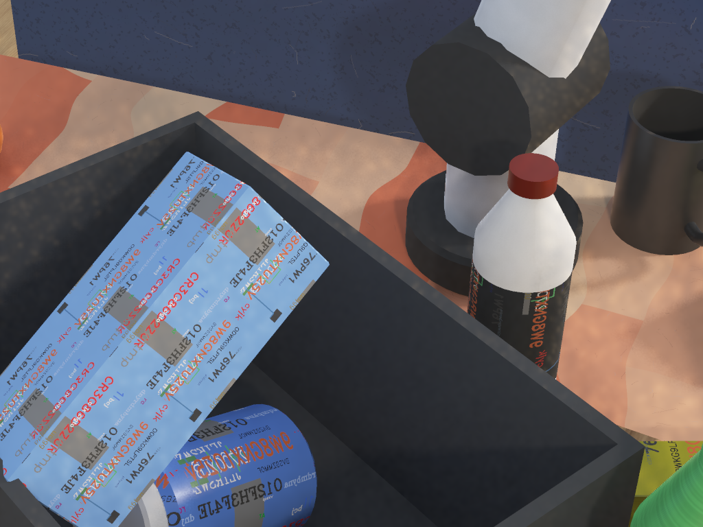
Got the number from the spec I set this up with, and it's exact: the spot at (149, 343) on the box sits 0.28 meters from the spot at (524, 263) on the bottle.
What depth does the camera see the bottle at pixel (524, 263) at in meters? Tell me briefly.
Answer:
0.919 meters.
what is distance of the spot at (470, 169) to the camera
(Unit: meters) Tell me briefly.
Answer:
It's 1.035 meters away.
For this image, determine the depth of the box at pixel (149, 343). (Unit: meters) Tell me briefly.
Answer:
It's 0.733 meters away.
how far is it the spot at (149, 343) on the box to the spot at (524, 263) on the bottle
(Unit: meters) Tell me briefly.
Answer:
I get 0.28 meters.
